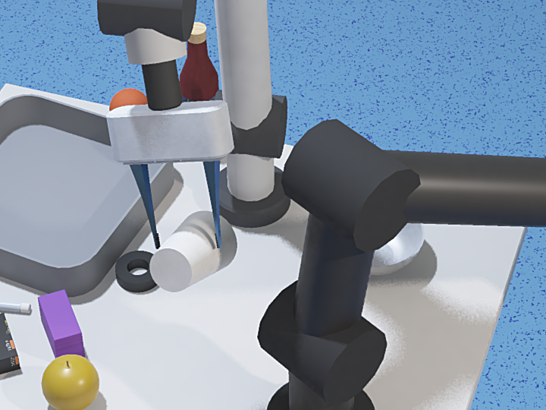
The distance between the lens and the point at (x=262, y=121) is 2.29 metres.
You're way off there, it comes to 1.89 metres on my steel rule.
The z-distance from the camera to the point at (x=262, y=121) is 1.89 metres.
